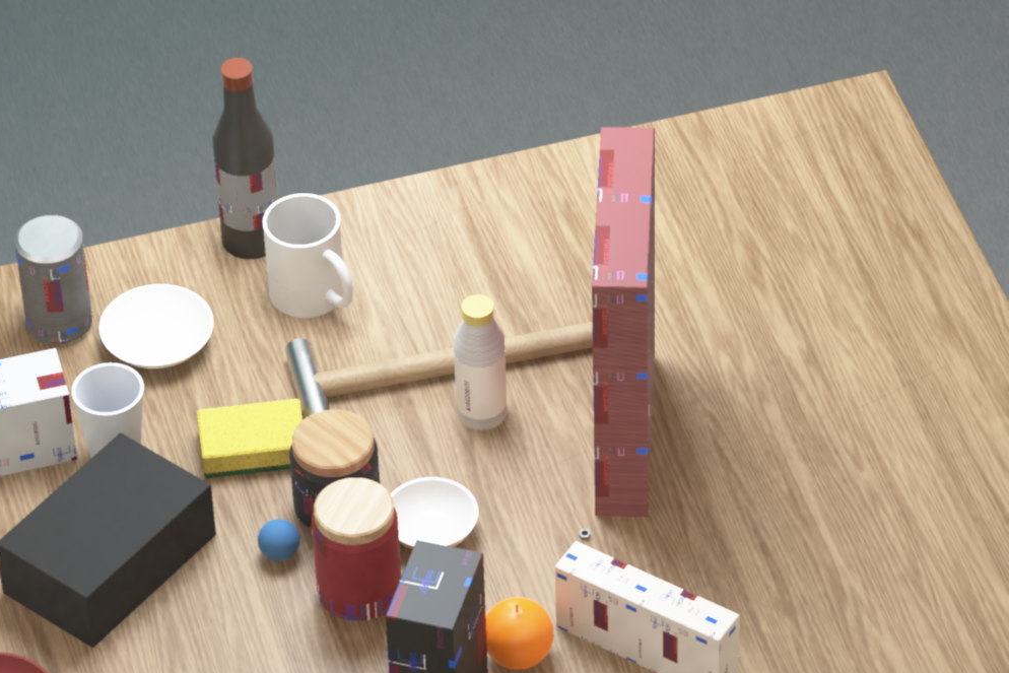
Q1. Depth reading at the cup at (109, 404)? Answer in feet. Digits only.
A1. 14.7

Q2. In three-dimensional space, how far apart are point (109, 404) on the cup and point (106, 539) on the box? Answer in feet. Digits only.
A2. 0.7

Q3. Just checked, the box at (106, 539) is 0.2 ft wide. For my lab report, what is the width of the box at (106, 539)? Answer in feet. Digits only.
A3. 0.2

